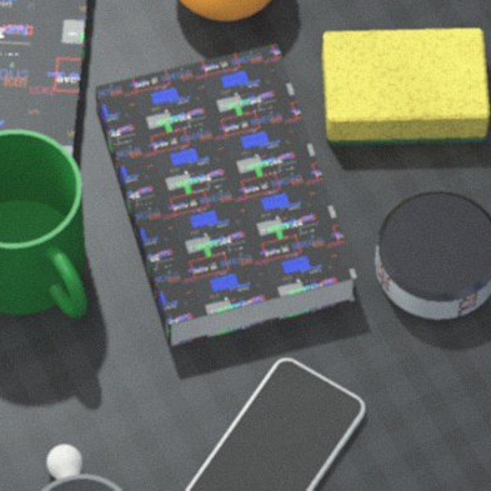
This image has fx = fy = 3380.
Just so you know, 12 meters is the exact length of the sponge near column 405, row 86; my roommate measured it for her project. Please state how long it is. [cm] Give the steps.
12 meters can't be right, so I'll go by the picture.
Distance from the camera: about 235.1 cm
Endpoints: (324, 88), (486, 85)
Size in the image = sqrt((486 - 324)^2 + (88 - 85)^2) = 162 px
True size = distance from the camera * size in the image / focal length = 235.1 * 162 / 3380 = 11.3 cm
